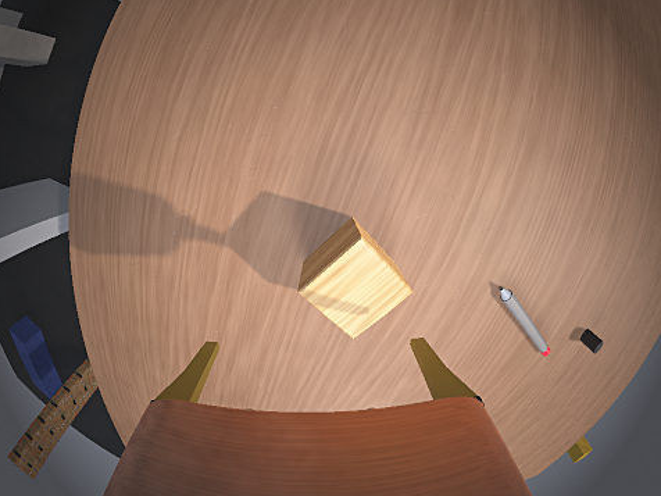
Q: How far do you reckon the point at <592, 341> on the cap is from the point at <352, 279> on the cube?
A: approximately 33 centimetres
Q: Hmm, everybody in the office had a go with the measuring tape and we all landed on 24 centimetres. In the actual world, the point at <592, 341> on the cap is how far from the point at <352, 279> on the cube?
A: 24 centimetres
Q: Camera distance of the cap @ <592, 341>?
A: approximately 14 centimetres
